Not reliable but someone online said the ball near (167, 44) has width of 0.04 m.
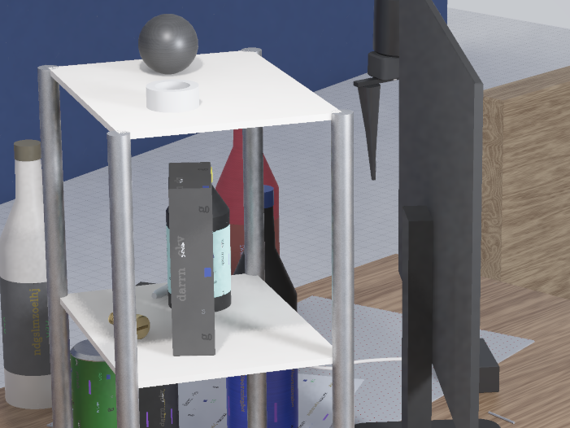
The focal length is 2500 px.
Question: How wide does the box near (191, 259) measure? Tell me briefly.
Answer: About 0.04 m across.

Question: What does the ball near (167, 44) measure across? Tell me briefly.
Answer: I'd estimate 0.06 m.

